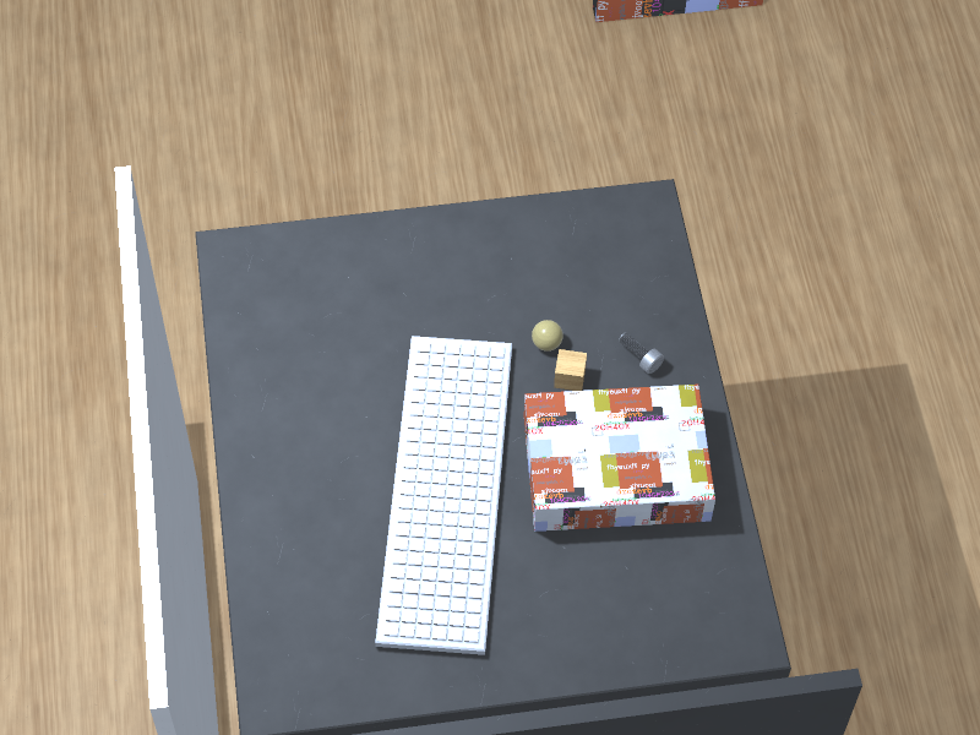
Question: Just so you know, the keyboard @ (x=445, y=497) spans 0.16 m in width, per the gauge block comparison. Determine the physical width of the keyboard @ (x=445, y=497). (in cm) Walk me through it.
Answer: Physical span ~ 16.0 cm (your figure)
Answer: 16.0 cm
